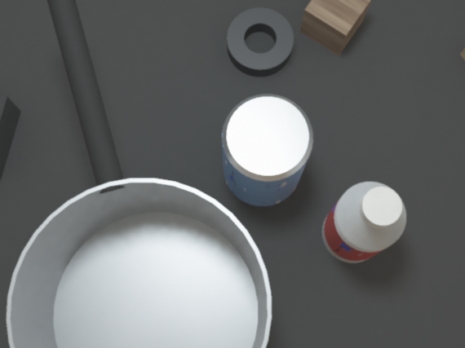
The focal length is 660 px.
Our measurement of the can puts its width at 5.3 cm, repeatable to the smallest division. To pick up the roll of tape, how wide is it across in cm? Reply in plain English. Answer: 4.8 cm wide.
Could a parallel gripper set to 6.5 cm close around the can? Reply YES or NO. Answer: YES
